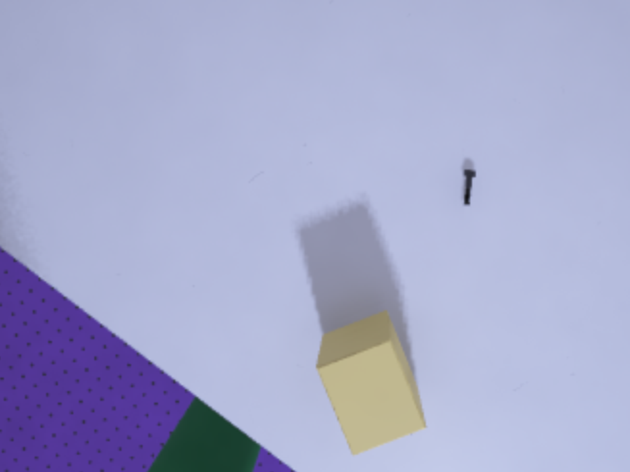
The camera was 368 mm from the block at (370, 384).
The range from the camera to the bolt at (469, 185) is 405 mm.
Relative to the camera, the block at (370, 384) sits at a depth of 368 mm.
